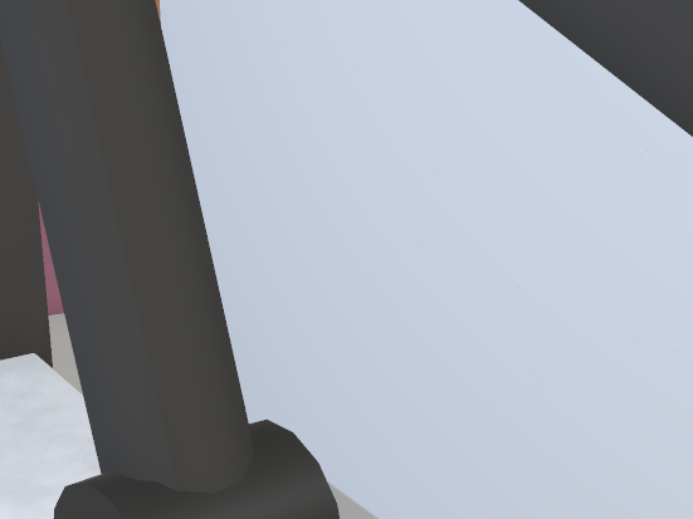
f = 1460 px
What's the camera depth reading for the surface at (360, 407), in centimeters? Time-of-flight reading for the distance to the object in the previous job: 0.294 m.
83 centimetres.

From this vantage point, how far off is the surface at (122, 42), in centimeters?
44.8 centimetres.

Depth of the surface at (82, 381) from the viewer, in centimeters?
46.7 centimetres.

